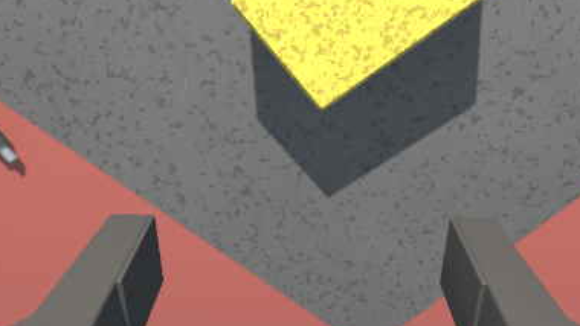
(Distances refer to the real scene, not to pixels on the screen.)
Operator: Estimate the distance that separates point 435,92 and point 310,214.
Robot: Around 10.2 cm
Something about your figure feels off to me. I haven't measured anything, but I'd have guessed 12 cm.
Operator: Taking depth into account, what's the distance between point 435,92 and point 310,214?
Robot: Around 10.2 cm
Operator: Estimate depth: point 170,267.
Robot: Around 31.4 cm
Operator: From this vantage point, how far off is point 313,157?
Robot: Around 26.5 cm
